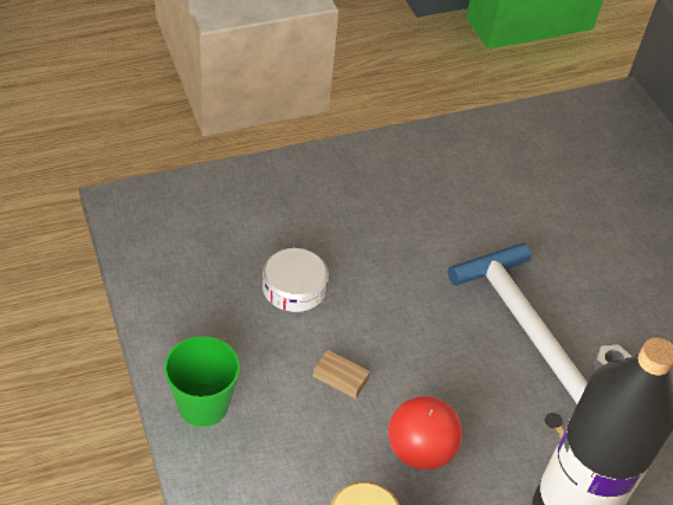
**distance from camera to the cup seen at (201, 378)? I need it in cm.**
125 centimetres.

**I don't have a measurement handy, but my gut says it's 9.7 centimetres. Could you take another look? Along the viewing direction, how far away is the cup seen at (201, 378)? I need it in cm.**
125 centimetres.

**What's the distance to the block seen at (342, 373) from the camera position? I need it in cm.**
126.7 centimetres.

